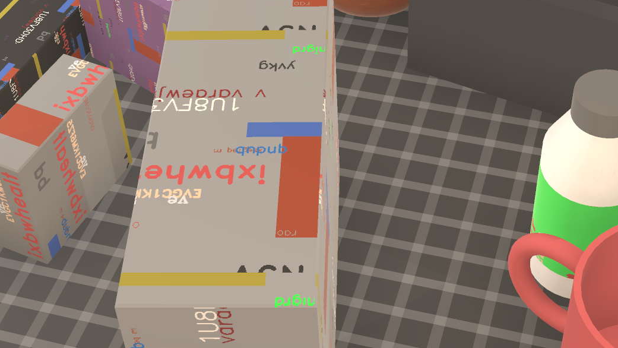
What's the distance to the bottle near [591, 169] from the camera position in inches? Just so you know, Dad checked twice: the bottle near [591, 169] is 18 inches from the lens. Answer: 18
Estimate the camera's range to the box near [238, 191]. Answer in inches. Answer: 15
